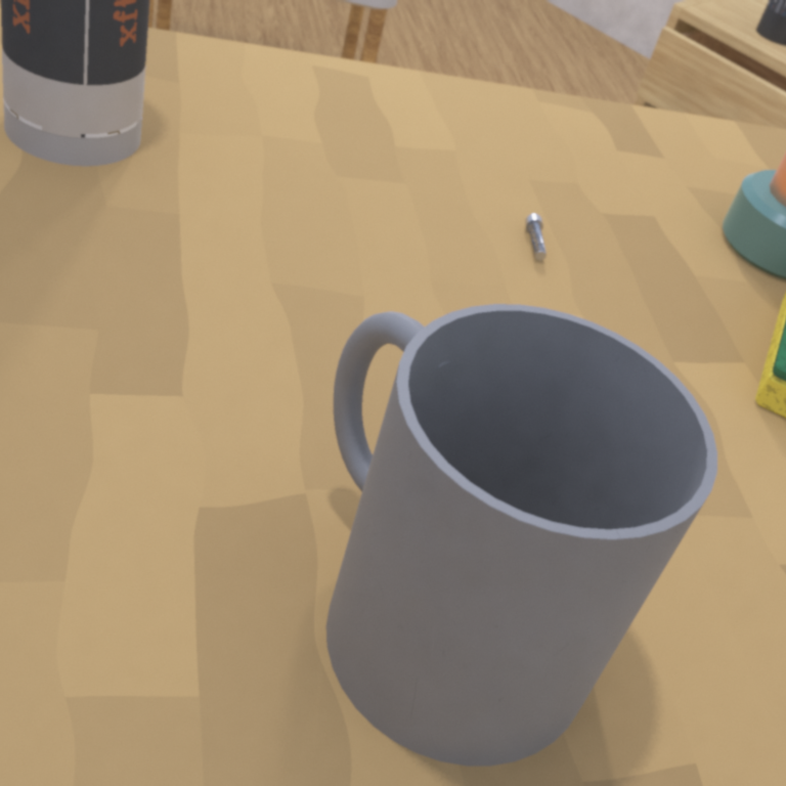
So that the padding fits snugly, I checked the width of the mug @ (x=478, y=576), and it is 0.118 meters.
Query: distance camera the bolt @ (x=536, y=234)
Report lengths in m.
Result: around 0.675 meters
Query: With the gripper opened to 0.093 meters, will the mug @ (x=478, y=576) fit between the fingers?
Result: no
